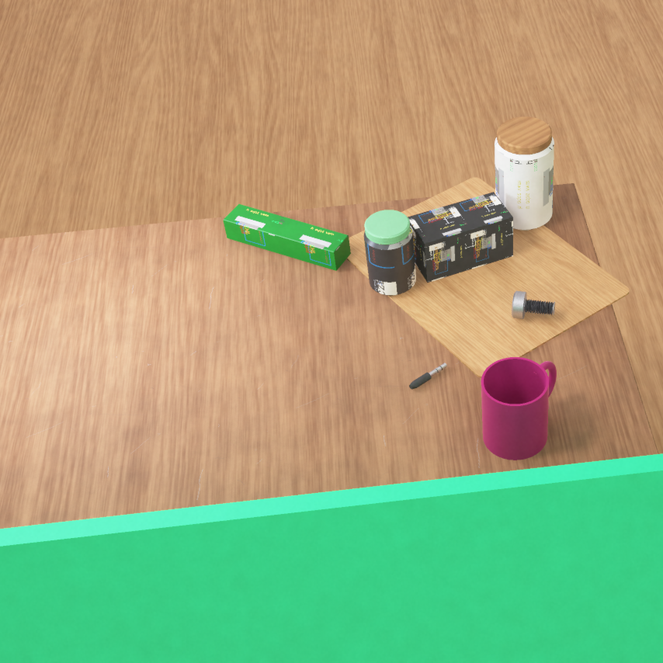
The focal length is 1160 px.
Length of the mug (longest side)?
about 0.13 m
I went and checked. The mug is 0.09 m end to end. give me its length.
0.09 m
